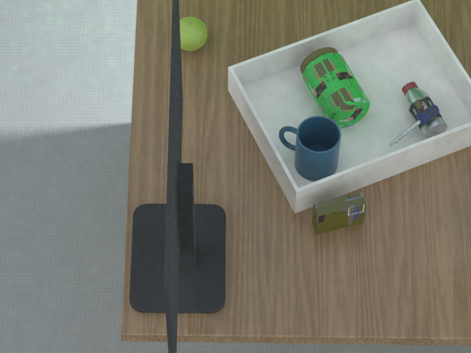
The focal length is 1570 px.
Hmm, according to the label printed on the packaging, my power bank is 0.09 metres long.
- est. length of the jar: 0.16 metres
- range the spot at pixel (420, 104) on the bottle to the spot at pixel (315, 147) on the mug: 0.21 metres
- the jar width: 0.08 metres
